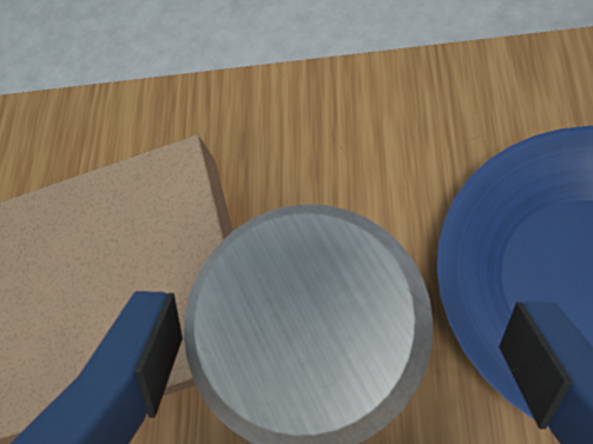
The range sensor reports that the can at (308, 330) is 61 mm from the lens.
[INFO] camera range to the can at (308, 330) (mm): 61
